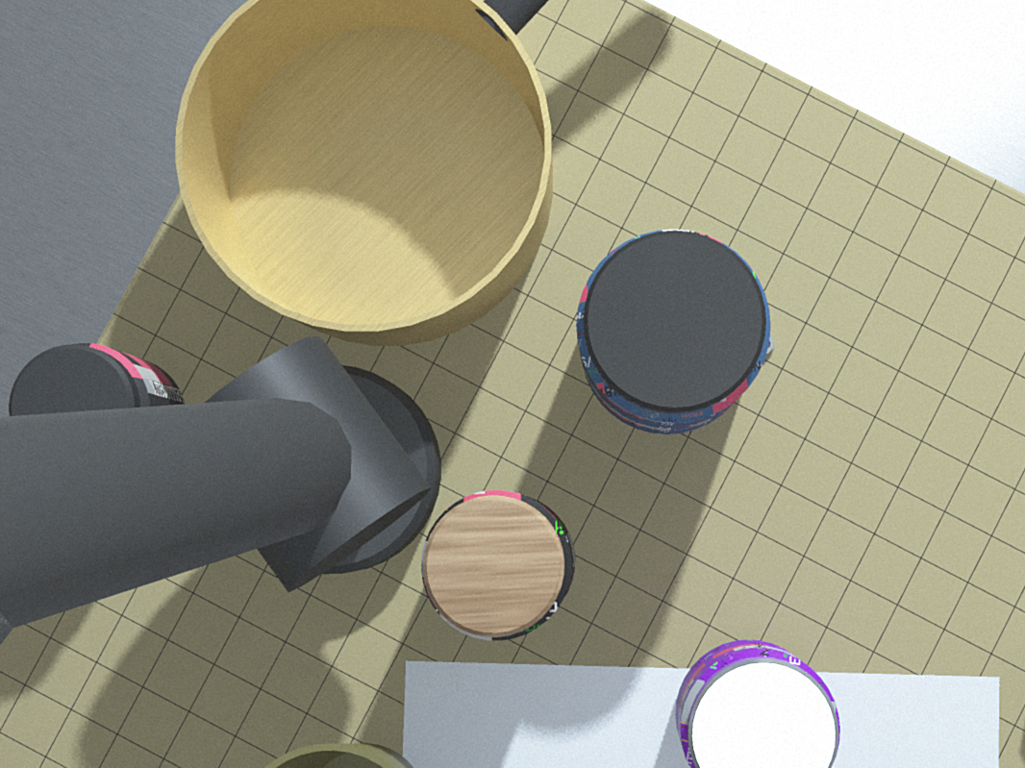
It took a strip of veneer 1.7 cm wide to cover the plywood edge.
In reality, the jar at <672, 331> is 9.2 cm wide.
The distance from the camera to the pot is 92.1 cm.
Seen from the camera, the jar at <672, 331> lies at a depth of 78.6 cm.
